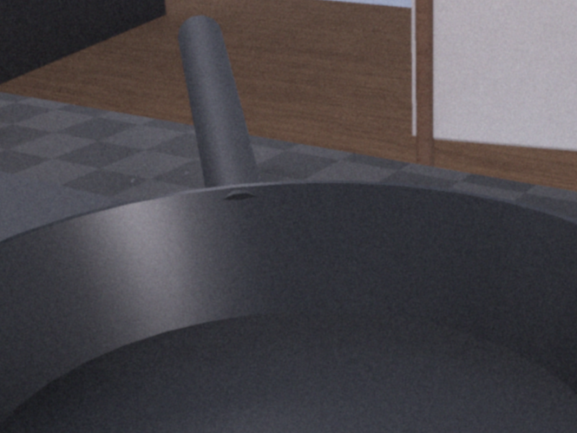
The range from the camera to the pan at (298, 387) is 368 mm.
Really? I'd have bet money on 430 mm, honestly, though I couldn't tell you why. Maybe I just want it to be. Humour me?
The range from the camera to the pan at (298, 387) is 368 mm.
